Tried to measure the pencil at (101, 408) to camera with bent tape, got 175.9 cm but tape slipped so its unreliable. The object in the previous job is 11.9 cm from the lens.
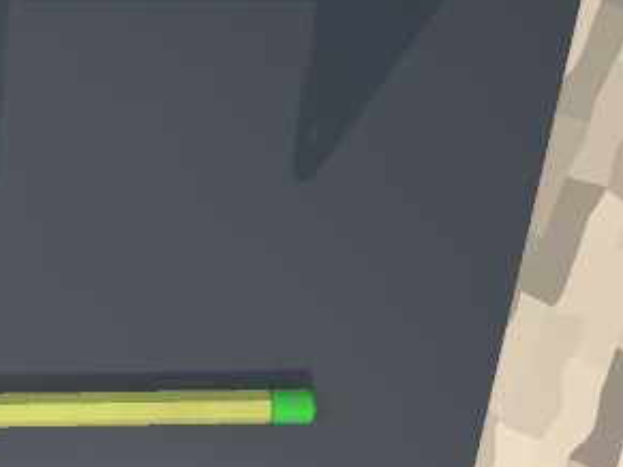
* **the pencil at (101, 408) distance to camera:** 17 cm
